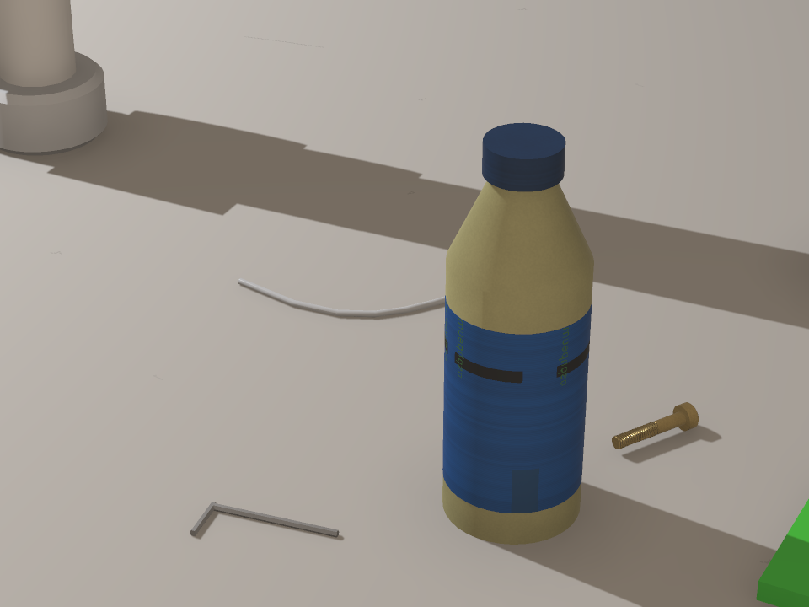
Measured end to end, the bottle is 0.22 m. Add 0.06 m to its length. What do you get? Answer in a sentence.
Going by the figure you gave, it's 0.28 m.

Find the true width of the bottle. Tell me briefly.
0.071 m

